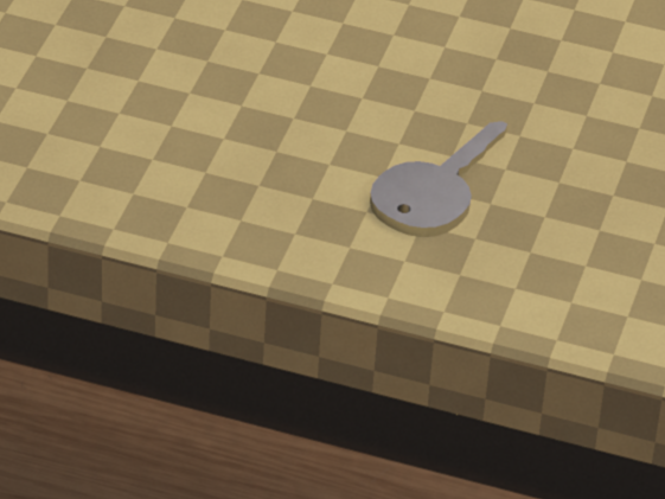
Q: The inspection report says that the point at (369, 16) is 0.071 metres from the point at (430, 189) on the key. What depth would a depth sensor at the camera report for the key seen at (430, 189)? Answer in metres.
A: around 0.797 metres
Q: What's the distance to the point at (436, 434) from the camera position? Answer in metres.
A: around 1.63 metres
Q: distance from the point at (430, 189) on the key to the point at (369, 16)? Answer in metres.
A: 0.071 metres
